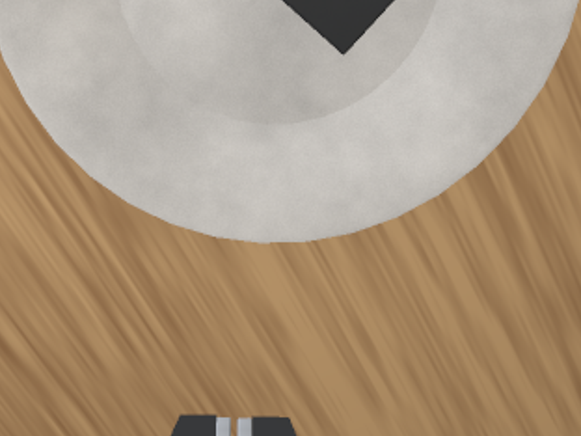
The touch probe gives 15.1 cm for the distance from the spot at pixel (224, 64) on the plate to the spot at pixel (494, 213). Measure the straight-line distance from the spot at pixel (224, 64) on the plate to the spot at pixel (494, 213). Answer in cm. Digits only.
15.1
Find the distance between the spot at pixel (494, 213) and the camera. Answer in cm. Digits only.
36.9
